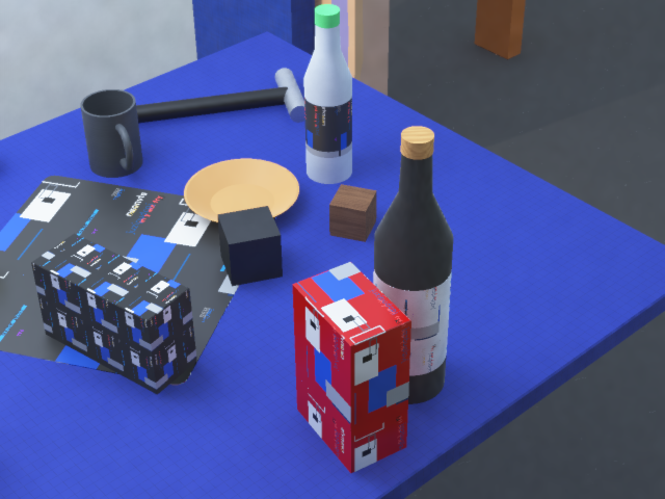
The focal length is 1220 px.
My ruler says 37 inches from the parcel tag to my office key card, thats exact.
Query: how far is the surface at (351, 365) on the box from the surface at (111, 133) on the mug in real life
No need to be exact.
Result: 24 inches
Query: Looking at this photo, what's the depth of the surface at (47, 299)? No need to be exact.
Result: 51 inches
